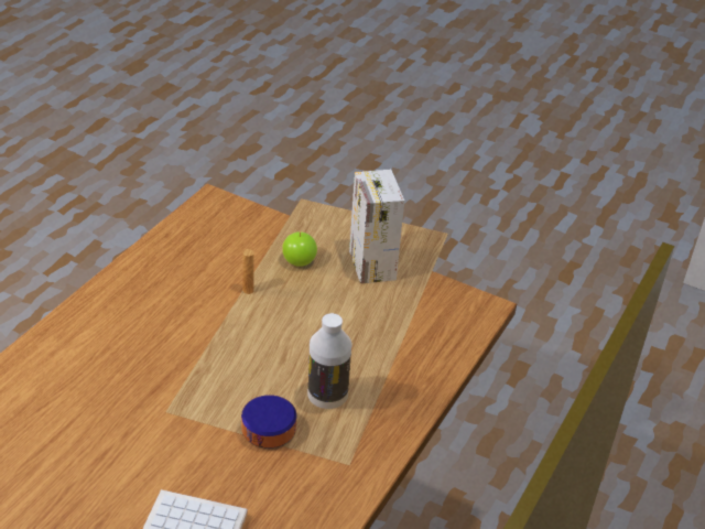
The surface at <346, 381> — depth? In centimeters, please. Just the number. 168
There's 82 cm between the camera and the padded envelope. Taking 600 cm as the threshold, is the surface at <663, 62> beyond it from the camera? No.
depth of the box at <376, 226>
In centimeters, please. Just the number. 186
